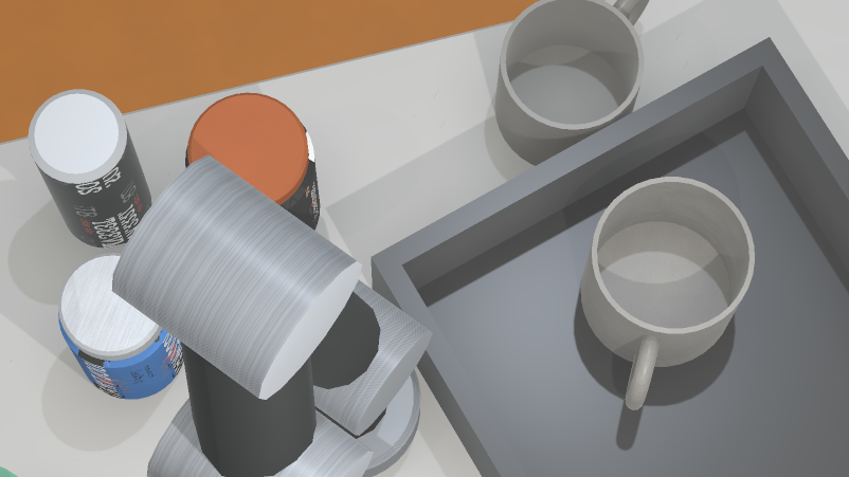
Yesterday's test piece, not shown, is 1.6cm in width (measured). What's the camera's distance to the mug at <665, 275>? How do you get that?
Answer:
Physical size ≈ 11.0 cm
Edges: (594, 331), (737, 209)
Size in pixels = √((737 − 594)² + (331 − 209)²) = 188 px
Focal length ≈ 2320 px
Depth = focal length × physical size ÷ size in pixels = 2320 × 11.0 ÷ 188 = 135.7 cm
